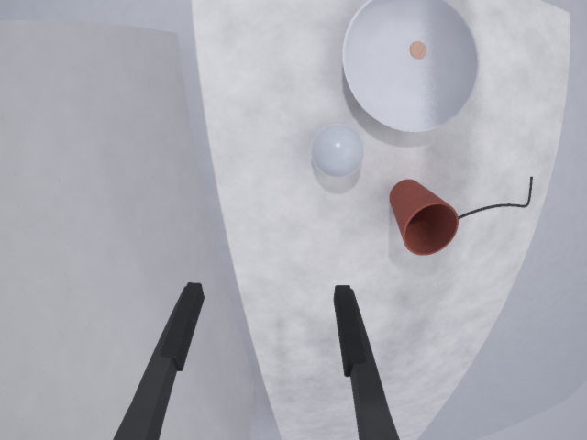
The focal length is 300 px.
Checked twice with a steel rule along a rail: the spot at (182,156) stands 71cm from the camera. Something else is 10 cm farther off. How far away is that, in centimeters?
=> 81 cm
